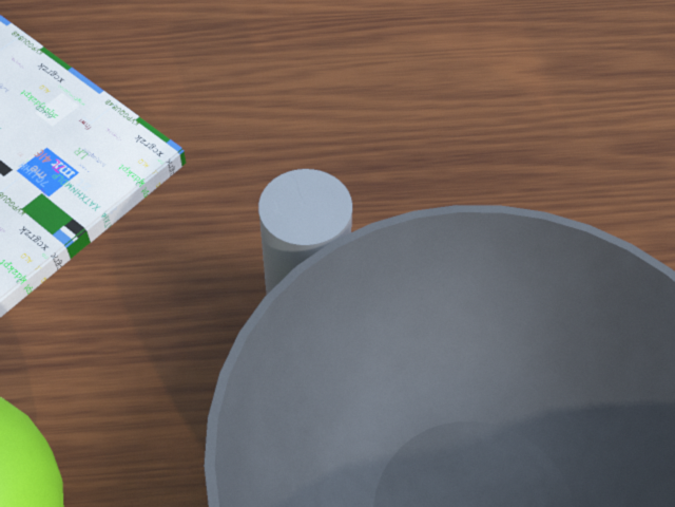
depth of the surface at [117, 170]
The depth is 432 millimetres.

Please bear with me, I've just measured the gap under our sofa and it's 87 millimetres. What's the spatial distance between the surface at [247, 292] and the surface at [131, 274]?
Around 47 millimetres.

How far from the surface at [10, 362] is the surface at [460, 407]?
Around 168 millimetres.

